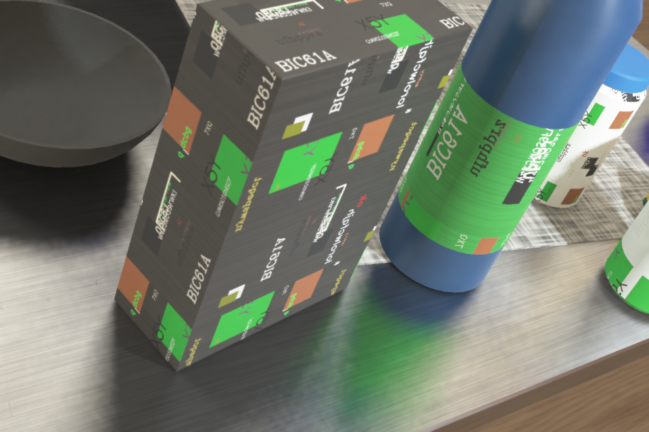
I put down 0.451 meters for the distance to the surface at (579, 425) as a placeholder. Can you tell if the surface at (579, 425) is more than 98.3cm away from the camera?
Yep

